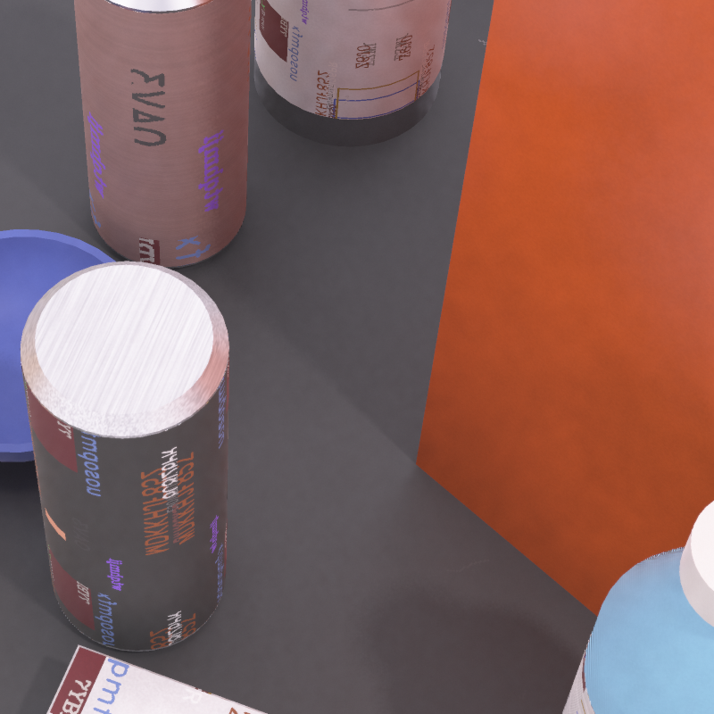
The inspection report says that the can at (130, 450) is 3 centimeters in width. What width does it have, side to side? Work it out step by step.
True size ≈ 3.0 cm (as stated)
No estimate is needed, so the answer is 3.0 cm.
